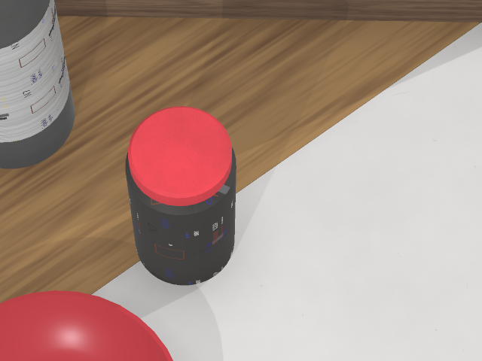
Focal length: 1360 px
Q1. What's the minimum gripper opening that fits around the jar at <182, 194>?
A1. Approximately 6.6 cm

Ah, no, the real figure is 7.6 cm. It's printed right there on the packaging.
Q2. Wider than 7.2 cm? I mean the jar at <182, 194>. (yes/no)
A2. Yes

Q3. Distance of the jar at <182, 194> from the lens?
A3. Approximately 92.8 cm

